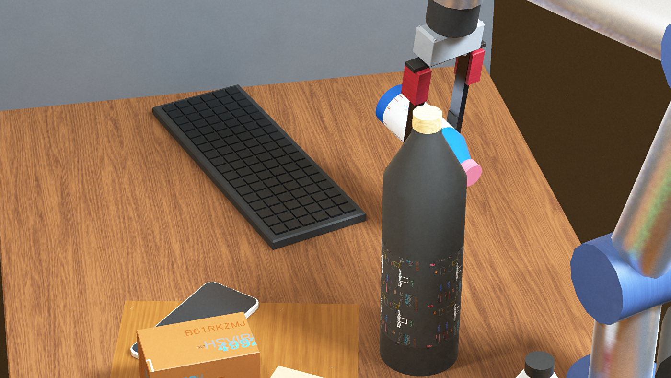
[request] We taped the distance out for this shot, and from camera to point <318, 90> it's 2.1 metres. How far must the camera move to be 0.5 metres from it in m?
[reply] It works out to 1.6 metres.
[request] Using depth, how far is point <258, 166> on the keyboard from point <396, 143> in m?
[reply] 0.17 metres
